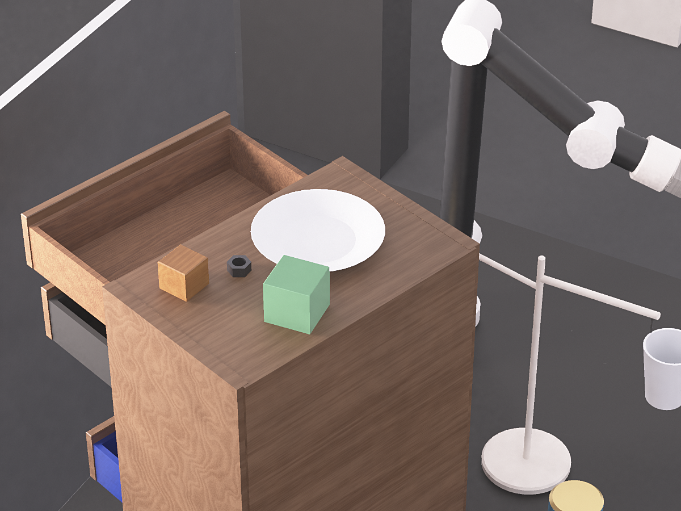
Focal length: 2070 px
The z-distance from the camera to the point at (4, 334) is 3.18 m.
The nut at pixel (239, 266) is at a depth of 2.51 m.
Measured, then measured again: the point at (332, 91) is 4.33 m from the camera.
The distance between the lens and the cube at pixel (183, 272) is 2.23 m.
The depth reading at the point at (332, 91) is 4.33 m.
